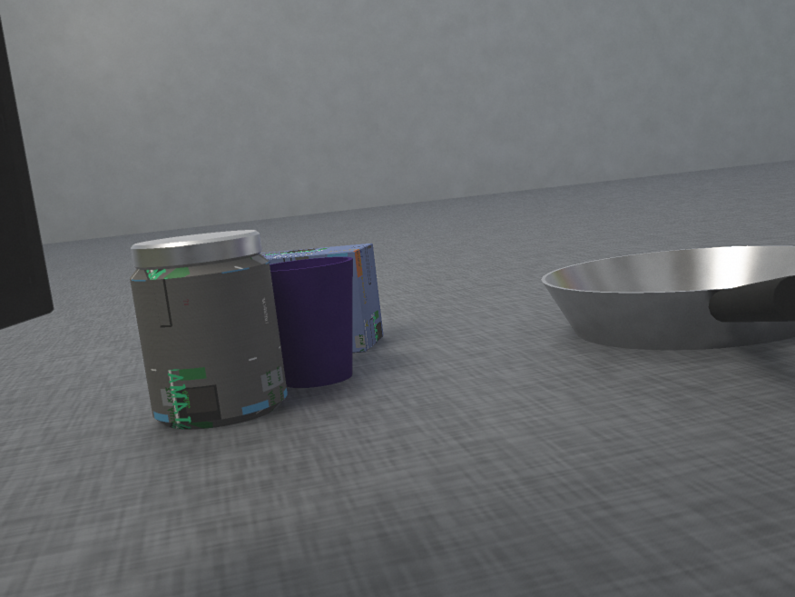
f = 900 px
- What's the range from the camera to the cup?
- approx. 61.1 centimeters
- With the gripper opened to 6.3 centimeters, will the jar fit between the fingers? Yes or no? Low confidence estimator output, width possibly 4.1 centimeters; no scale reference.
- no
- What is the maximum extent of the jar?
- approx. 11.5 centimeters
